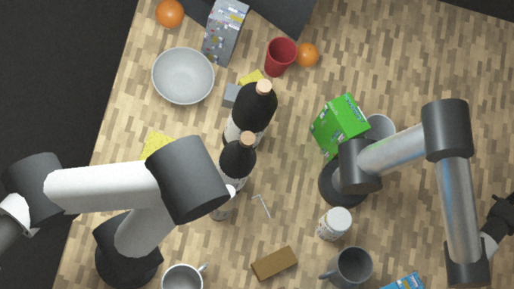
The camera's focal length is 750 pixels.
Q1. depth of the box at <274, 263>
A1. Approx. 1.69 m.

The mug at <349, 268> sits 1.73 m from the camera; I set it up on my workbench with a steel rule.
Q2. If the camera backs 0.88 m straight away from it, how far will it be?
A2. 2.61 m.

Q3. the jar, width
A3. Approx. 0.06 m.

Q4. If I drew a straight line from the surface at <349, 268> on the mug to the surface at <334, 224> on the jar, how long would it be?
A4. Approx. 0.14 m.

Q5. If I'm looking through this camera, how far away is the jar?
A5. Approx. 1.65 m.

